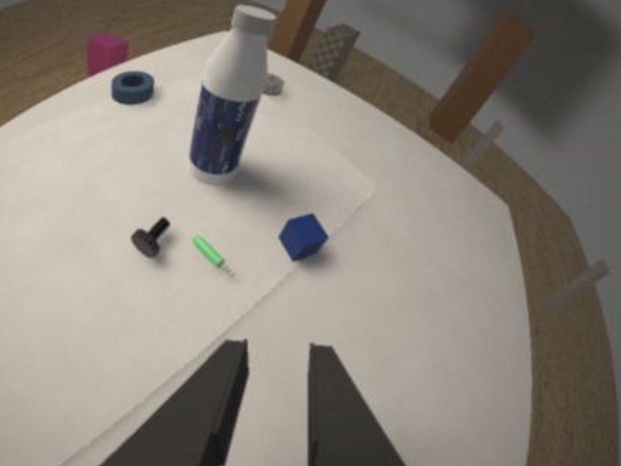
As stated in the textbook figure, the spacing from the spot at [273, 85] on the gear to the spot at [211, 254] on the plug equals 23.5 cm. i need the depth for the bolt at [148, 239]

It's 15.2 cm away.

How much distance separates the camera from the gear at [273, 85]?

The depth is 31.9 cm.

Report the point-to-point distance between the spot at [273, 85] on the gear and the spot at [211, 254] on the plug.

No need to estimate: it's 23.5 cm.

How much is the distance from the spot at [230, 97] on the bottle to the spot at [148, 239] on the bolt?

9.5 cm

